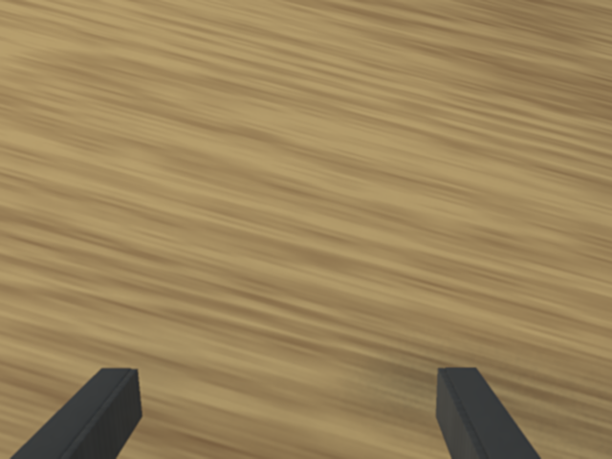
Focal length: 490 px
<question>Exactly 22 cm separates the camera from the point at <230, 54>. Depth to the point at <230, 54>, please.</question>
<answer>22 cm.</answer>
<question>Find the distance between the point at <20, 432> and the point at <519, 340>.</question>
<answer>16.9 cm.</answer>
